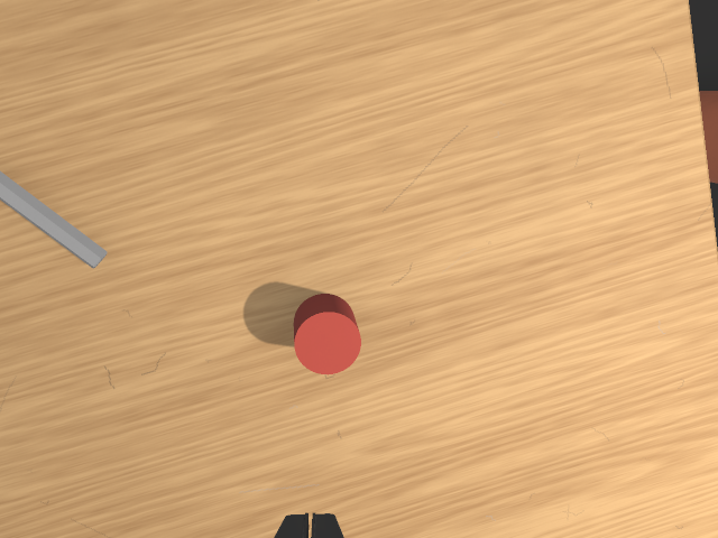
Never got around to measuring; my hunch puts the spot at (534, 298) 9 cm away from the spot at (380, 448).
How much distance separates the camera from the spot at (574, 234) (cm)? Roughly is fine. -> ~28 cm
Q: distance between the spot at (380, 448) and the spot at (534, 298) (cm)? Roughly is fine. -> ~10 cm
